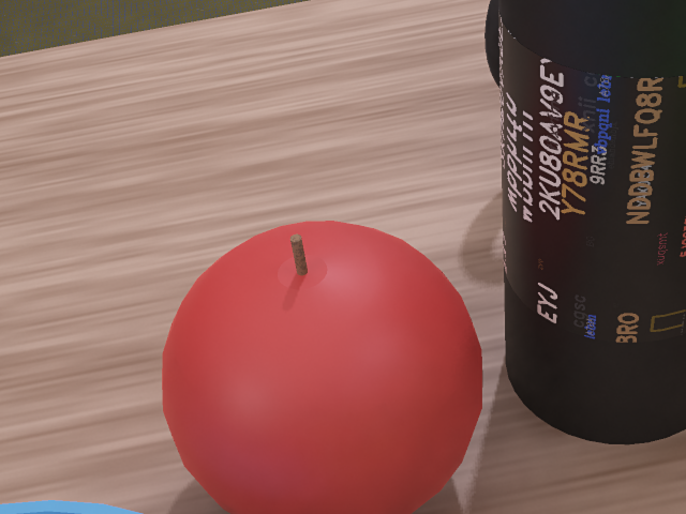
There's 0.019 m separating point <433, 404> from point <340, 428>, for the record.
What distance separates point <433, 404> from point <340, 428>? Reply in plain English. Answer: Straight line: 0.019 m.
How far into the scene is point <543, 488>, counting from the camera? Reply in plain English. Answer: The depth is 0.238 m.
